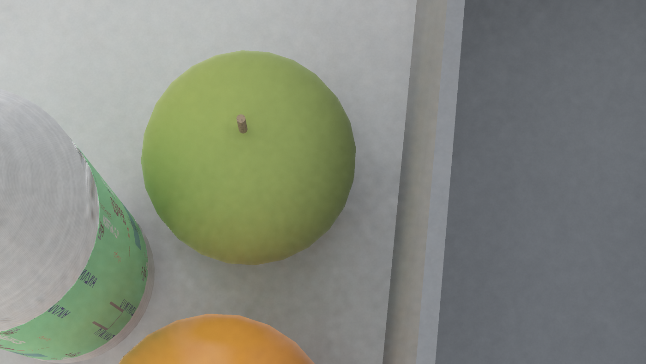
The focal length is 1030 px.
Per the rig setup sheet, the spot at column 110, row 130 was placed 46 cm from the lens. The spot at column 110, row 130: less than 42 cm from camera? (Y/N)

N

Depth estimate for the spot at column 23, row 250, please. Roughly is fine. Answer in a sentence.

That's 29 cm.

